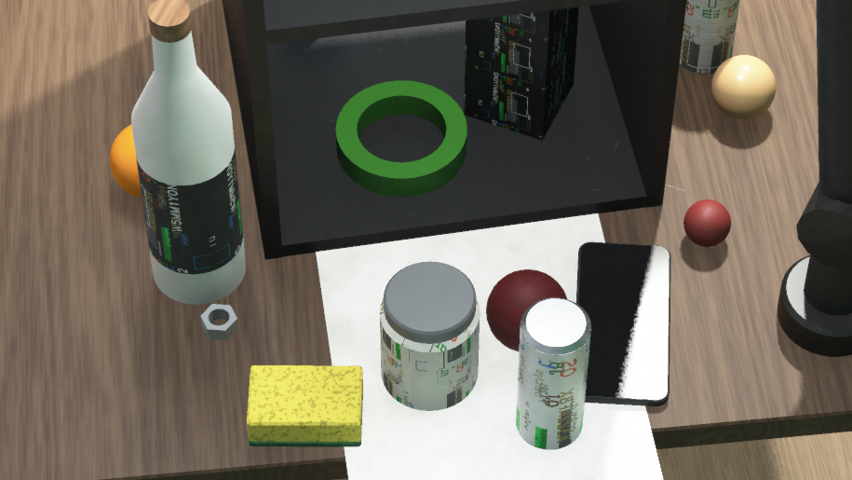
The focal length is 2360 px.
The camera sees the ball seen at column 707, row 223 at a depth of 6.4ft.
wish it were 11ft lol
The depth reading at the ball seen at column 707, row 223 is 6.4ft.
